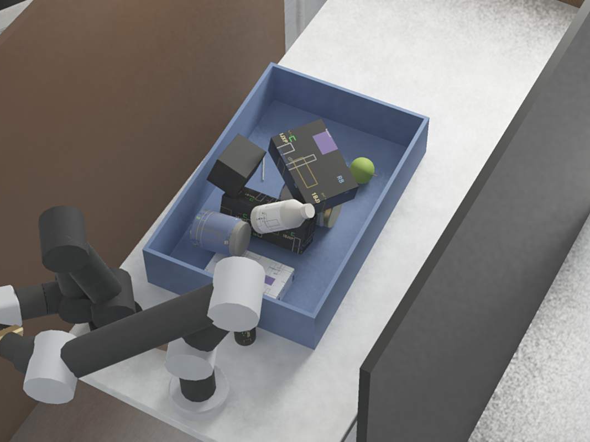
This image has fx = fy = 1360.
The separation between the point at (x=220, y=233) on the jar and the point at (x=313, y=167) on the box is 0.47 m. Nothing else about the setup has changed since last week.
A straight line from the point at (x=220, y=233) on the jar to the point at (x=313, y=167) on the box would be 0.47 m long.
